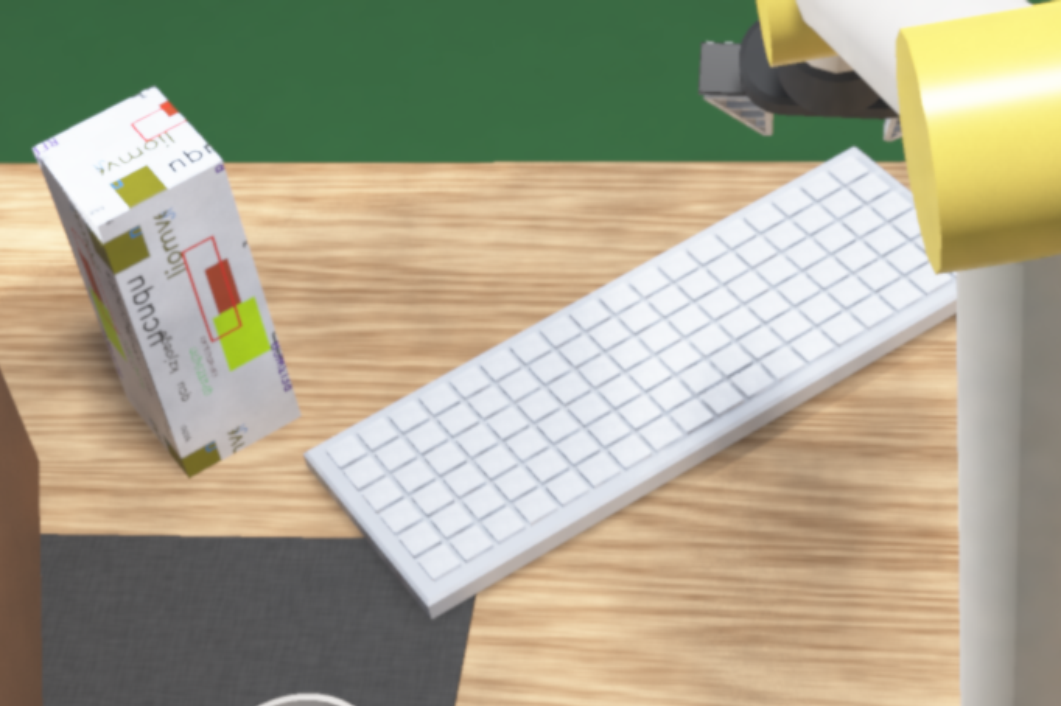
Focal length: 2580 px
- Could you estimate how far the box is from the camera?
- Around 1.28 m.
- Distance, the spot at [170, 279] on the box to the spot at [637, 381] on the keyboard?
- Around 0.25 m.
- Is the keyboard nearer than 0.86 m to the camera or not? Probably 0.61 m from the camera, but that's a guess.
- Nope.
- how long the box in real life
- Around 0.2 m.
